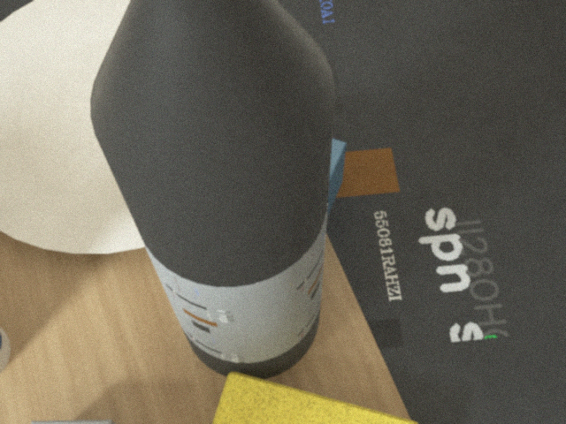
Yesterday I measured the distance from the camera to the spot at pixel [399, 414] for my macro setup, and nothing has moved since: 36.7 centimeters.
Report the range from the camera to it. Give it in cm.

36.7 centimeters

